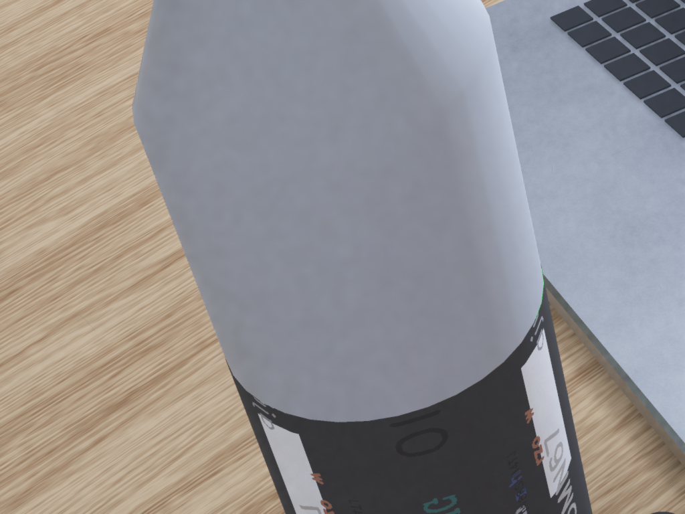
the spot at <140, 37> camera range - 0.894 m.
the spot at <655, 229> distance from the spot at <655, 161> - 0.047 m.
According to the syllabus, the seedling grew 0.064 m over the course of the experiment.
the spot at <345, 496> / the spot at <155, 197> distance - 0.382 m.
